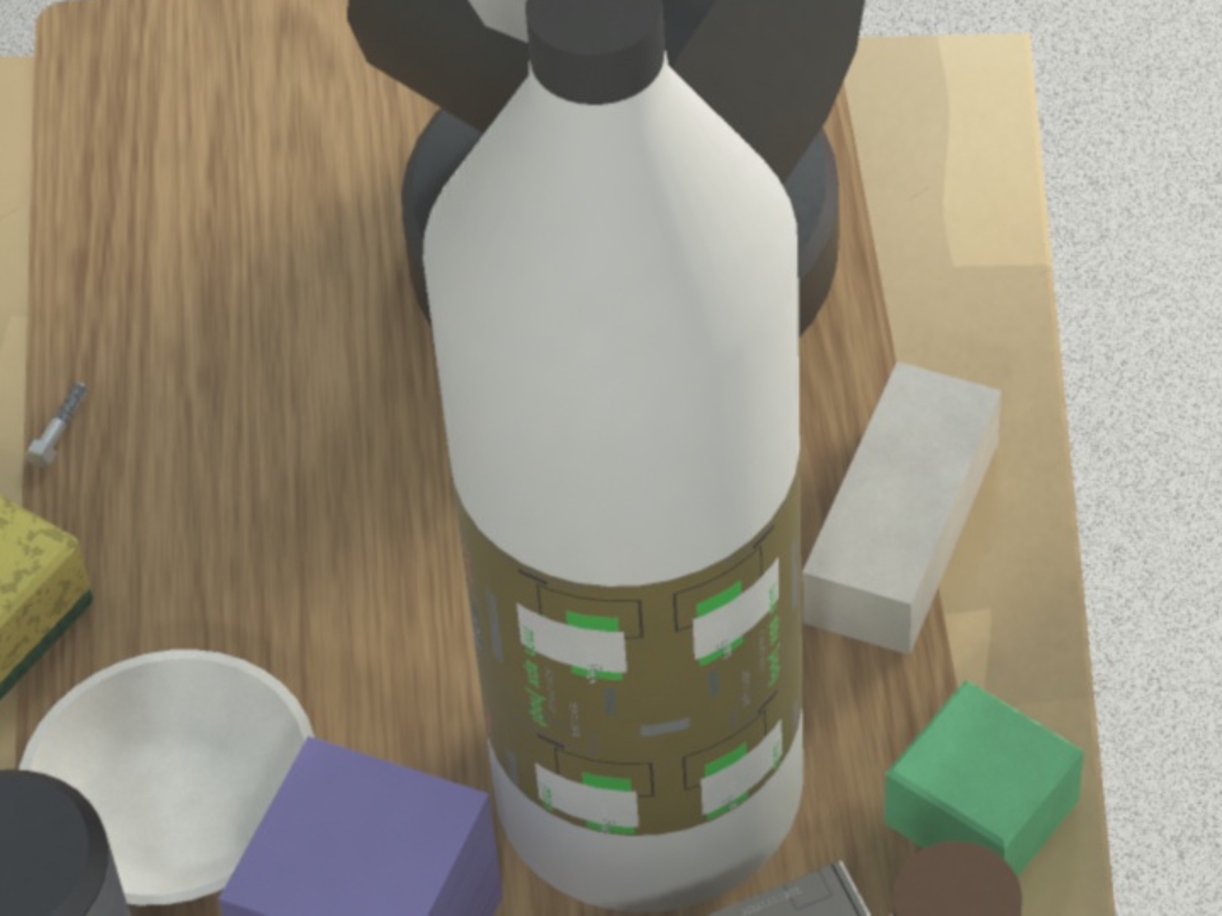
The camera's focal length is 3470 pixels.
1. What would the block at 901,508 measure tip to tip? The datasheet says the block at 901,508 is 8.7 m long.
It looks closer to 8.7 cm, so I'd double-check that 8.7 m.
